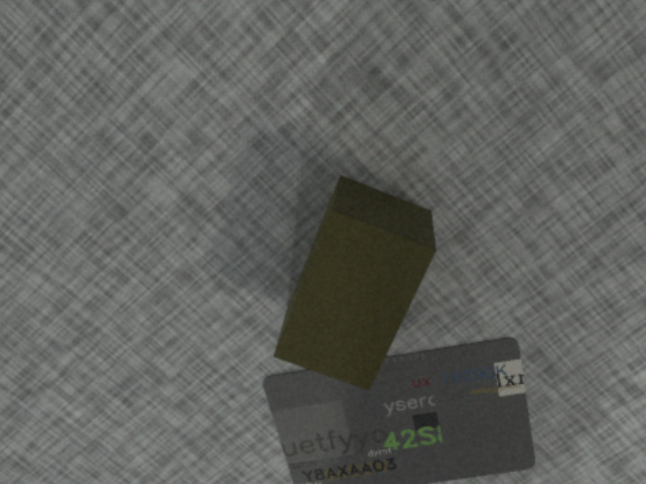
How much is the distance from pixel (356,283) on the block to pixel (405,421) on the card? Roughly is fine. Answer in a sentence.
I'd say 7 centimeters.
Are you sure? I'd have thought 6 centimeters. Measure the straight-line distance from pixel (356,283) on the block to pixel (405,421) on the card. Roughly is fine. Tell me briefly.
Roughly 7 centimeters.
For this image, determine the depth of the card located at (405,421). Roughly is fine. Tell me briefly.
About 25 centimeters from the camera.
